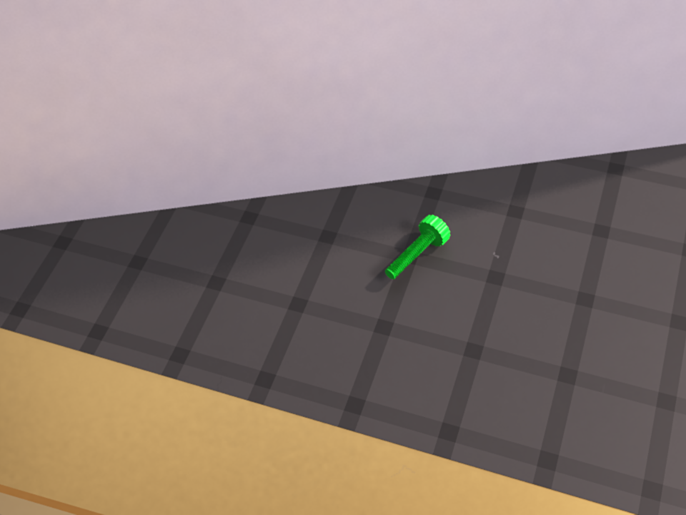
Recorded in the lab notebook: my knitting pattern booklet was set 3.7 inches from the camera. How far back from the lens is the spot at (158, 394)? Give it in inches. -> ~13.4 inches.
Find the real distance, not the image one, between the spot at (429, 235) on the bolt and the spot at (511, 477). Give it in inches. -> ~3.8 inches.
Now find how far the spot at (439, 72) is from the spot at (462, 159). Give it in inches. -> ~1.9 inches.
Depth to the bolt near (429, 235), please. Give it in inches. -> ~14.4 inches.
